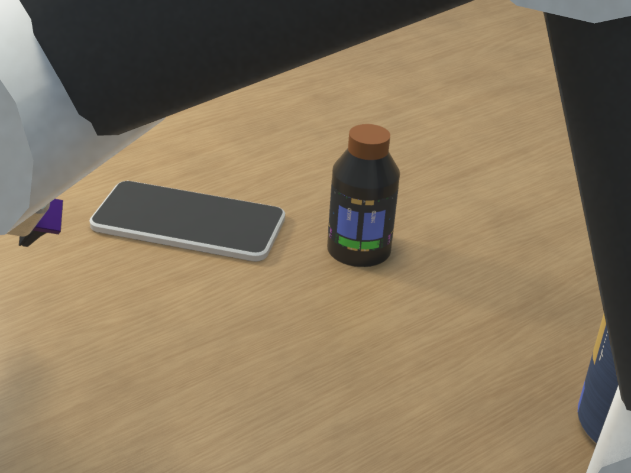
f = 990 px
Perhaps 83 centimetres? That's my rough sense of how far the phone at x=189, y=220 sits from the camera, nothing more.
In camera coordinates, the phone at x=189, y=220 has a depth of 78 centimetres.
